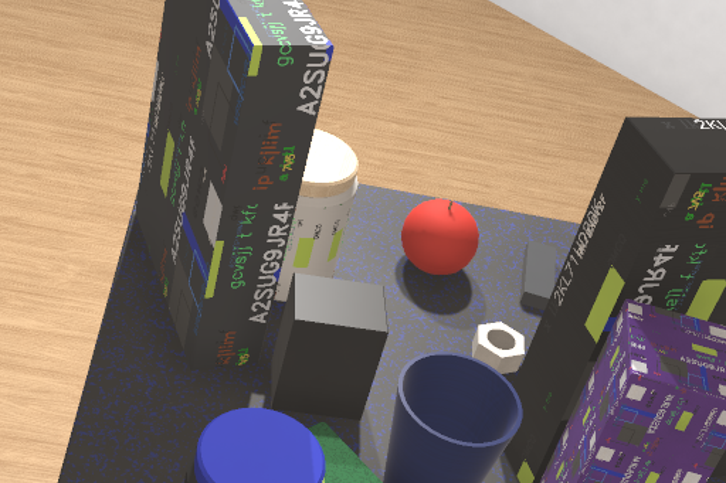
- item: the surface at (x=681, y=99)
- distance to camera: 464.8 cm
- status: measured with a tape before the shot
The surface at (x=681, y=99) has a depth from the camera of 464.8 cm.
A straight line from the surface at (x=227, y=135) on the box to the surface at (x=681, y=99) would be 392.4 cm long.
